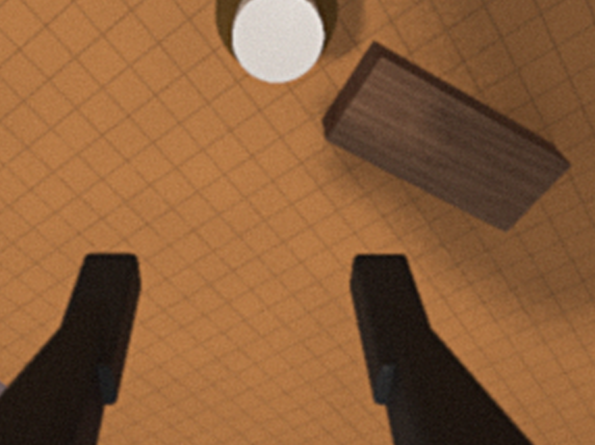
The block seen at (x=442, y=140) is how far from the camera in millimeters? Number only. 300
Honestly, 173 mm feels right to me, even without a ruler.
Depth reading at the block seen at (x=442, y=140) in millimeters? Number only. 300
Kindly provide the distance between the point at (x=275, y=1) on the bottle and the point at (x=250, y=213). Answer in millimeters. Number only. 170
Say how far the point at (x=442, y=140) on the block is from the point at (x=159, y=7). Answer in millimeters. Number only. 151
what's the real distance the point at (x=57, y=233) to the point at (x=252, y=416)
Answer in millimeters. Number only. 209
